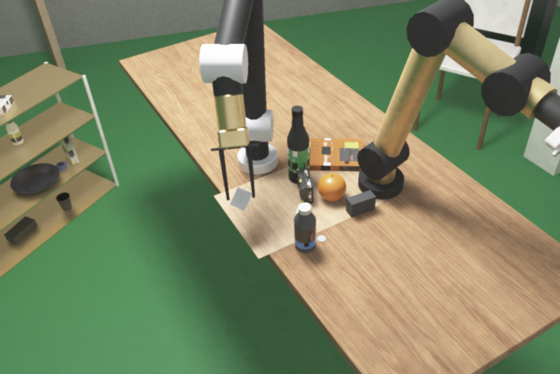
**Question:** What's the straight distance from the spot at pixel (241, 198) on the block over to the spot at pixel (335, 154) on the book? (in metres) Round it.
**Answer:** The distance from the spot at pixel (241, 198) on the block to the spot at pixel (335, 154) on the book is 0.4 m.

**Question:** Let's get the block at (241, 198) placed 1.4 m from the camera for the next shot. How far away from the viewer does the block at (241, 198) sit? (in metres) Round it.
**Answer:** Measured from the camera, the block at (241, 198) is 1.35 m away.

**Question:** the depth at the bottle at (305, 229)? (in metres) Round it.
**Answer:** Relative to the camera, the bottle at (305, 229) sits at a depth of 1.32 m.

